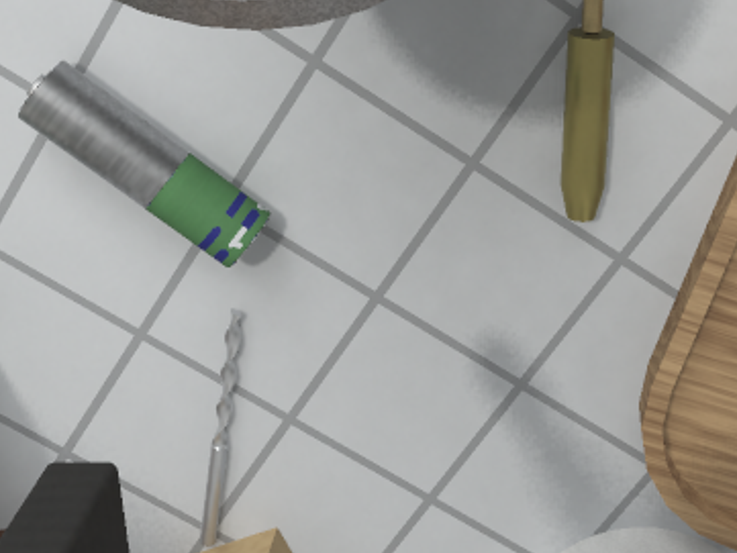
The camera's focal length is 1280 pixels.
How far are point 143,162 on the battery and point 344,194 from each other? roughly 40 millimetres
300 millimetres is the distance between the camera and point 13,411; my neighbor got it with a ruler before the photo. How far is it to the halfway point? 150 millimetres
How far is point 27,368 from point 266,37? roughly 95 millimetres
